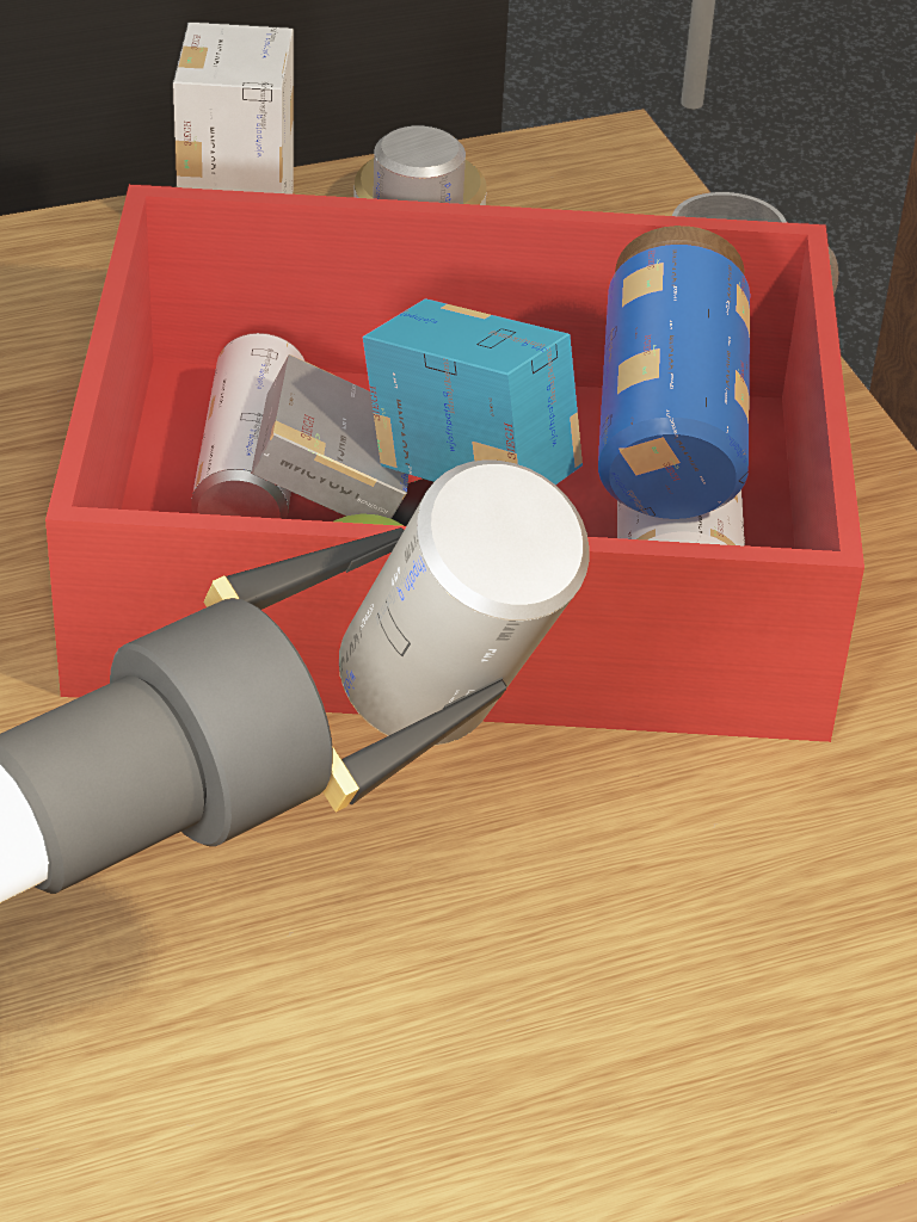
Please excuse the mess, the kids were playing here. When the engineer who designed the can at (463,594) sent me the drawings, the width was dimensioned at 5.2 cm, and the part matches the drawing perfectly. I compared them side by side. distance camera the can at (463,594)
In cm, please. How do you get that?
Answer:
Actual size = 5.2 cm (your figure)
Edges: (392, 553), (531, 654)
Size in the image = sqrt((531 - 392)^2 + (654 - 553)^2) = 172 px
Focal length: about 2600 px
Depth = focal length * actual size / size in the image = 2600 * 5.2 / 172 = 78.6 cm
